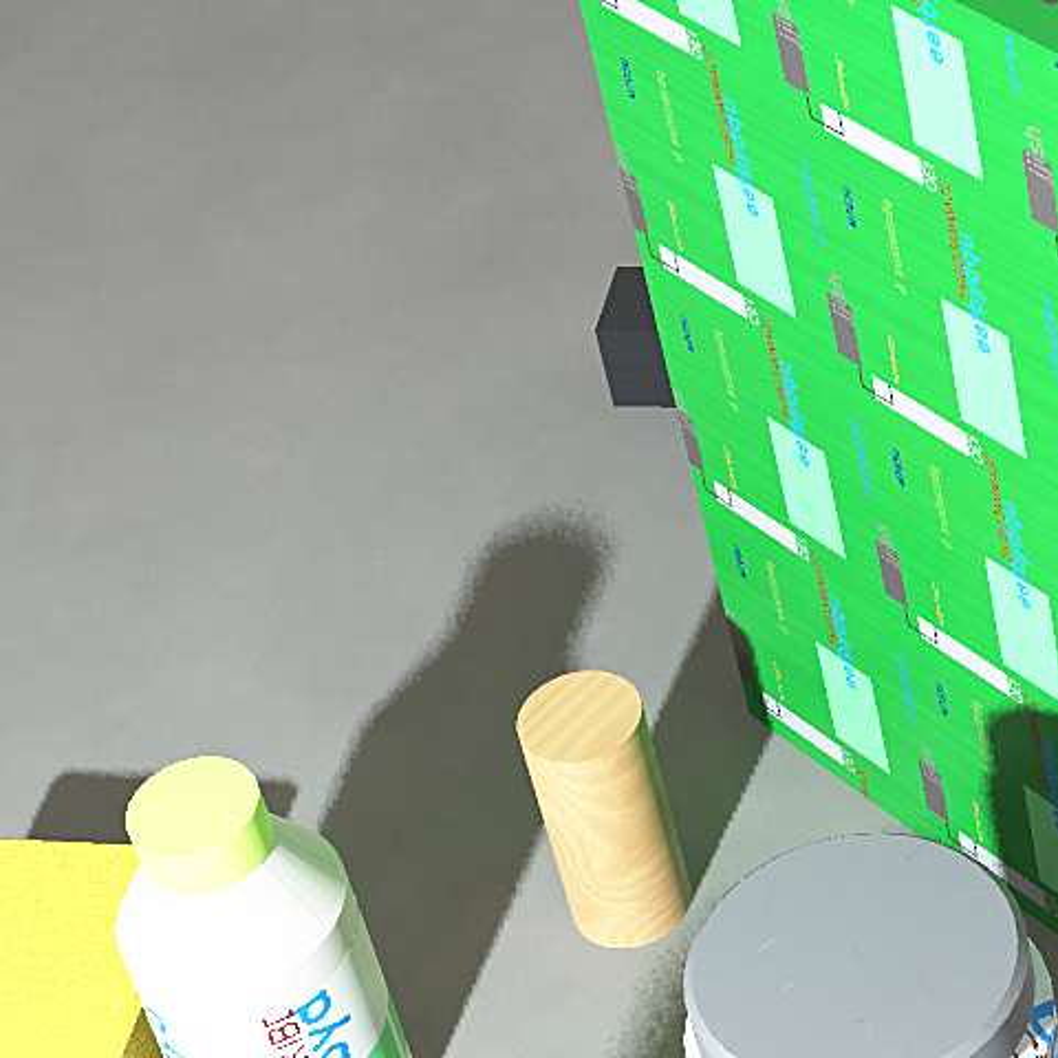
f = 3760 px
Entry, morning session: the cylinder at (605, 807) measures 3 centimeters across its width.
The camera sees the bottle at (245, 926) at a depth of 86 centimeters.
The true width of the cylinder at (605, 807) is 3 centimeters.
